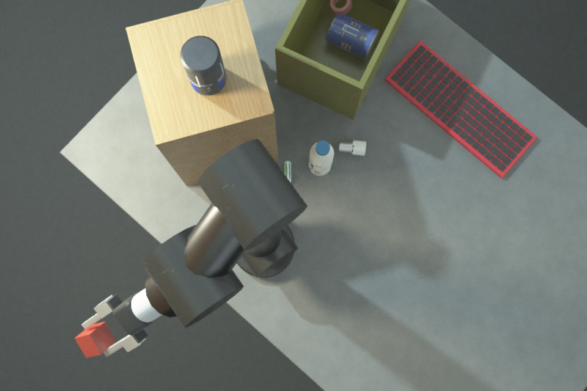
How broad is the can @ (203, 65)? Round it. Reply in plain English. 6 centimeters, roughly.
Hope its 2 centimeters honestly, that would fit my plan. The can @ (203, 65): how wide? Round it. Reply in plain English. Close to 6 centimeters.
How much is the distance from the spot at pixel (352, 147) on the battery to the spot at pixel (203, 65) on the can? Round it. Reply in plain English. The distance is about 55 centimeters.
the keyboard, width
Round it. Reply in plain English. 13 centimeters, roughly.
